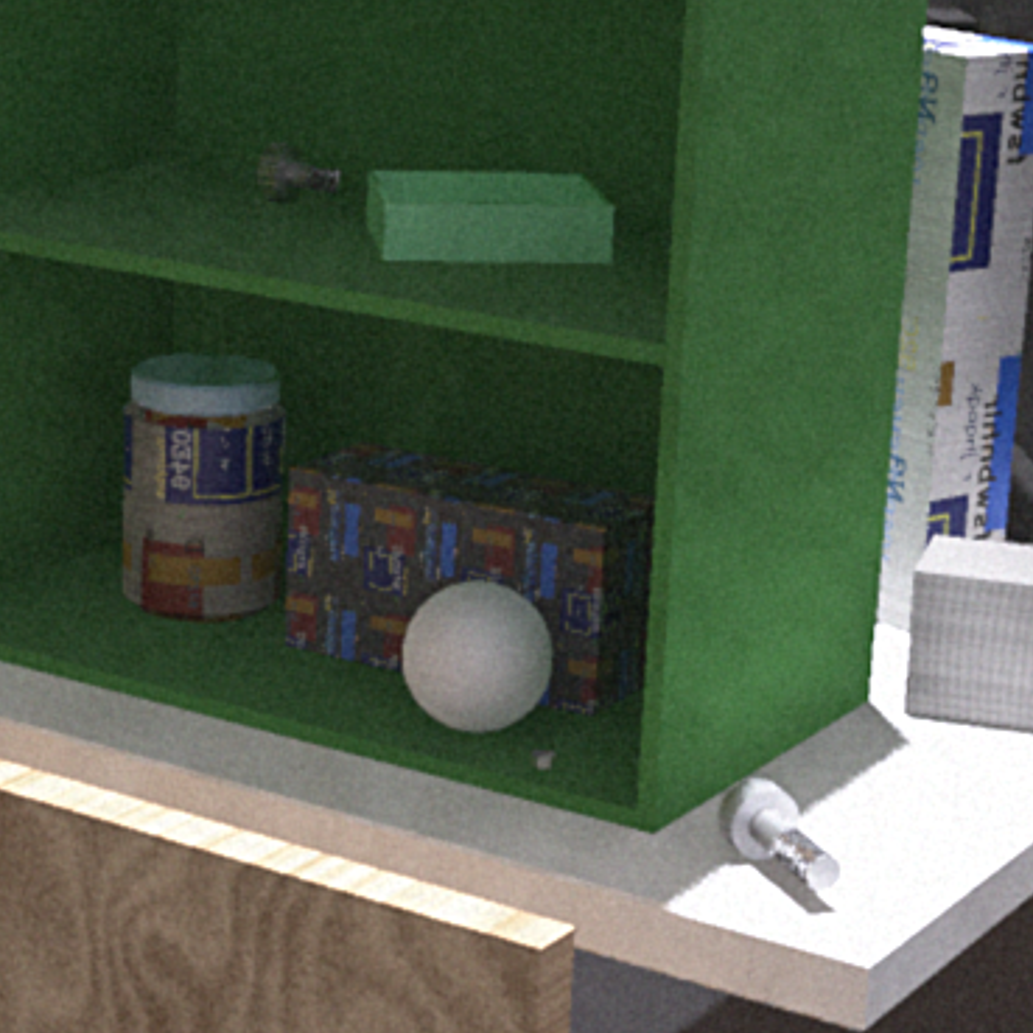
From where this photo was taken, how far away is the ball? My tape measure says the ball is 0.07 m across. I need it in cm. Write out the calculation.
Actual span ~ 7.0 cm (as stated)
Endpoints: (404, 656), (550, 656)
Span in the image = 550 - 404 = 146 px
Focal length ~ 3080 px
Depth = focal length * actual span / span in the image = 3080 * 7.0 / 146 = 147.7 cm
